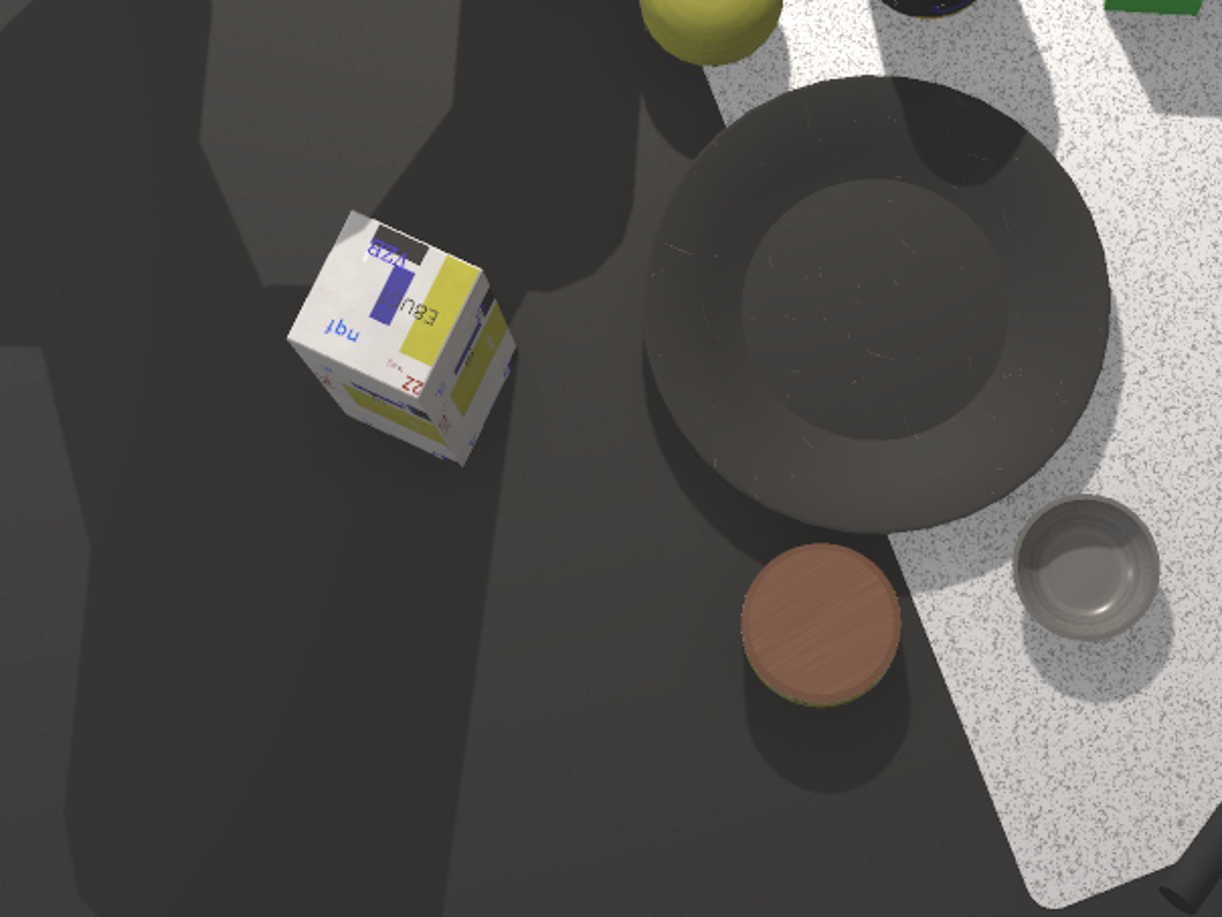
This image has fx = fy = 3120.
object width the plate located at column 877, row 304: 0.26 meters
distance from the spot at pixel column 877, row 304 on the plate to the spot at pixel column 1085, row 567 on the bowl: 0.18 meters
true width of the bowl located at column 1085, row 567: 0.08 meters
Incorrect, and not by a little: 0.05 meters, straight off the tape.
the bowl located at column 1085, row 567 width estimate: 0.05 meters
